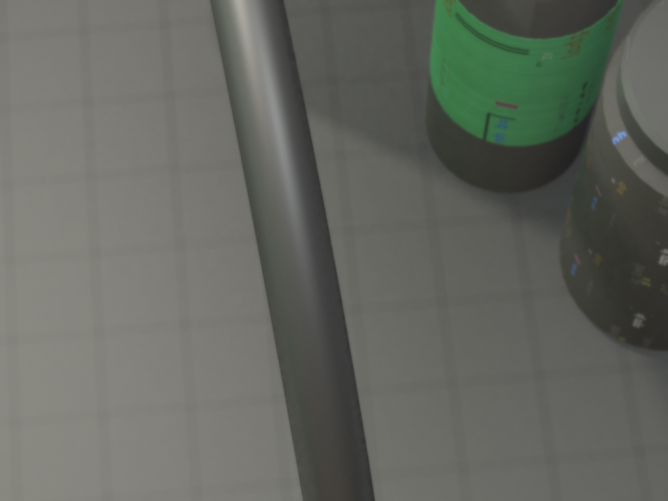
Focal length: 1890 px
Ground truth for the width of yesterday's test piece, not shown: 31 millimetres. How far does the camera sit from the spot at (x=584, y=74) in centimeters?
Roughly 61.8 cm

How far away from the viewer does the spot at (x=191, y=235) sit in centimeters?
Roughly 68.4 cm

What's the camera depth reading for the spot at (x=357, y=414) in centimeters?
Roughly 37.3 cm

